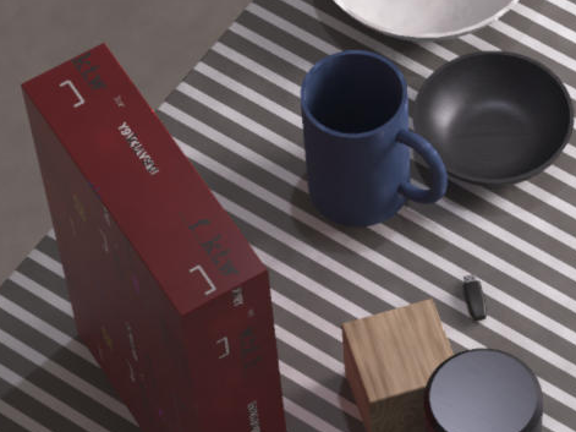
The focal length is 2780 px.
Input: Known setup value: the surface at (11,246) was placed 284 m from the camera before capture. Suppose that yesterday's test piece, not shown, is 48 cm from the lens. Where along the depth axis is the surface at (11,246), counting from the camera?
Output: It looks closer to 284 cm, so I'd double-check that 284 m.
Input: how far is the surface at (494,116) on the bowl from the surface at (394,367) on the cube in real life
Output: 25 cm
